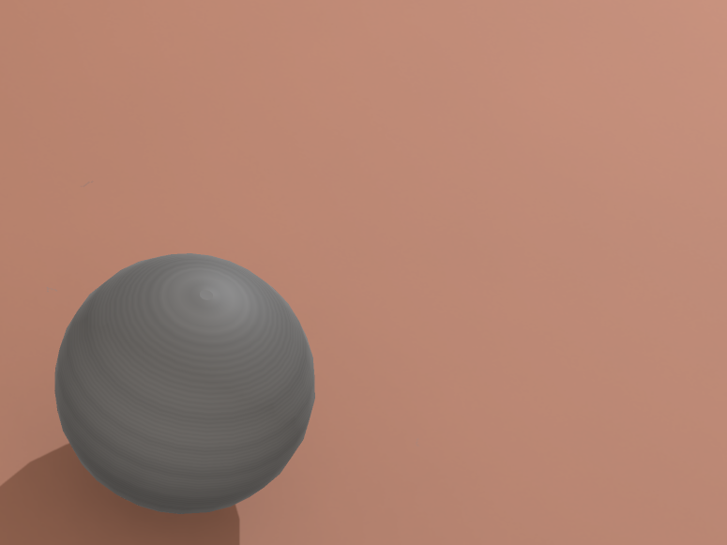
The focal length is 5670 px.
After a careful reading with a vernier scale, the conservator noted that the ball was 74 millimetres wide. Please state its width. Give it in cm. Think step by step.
Physical size ≈ 7.4 cm (given)
No estimate is needed, so the answer is 7.4 cm.
